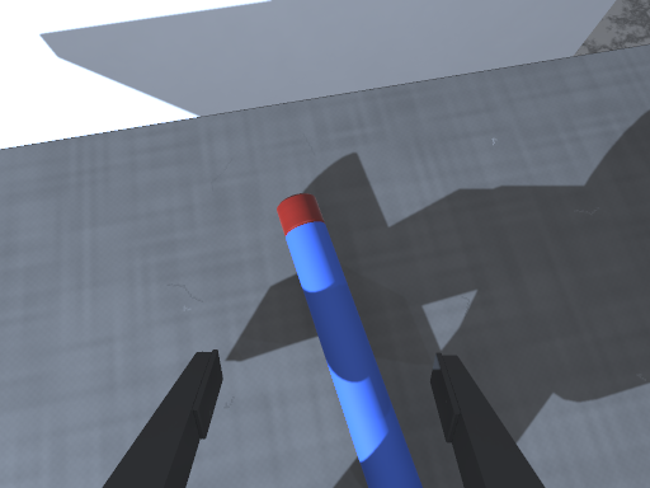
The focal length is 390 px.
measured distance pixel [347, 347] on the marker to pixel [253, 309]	0.039 m
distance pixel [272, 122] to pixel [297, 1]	0.416 m
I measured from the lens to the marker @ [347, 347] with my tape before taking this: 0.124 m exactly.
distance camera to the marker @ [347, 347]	0.124 m
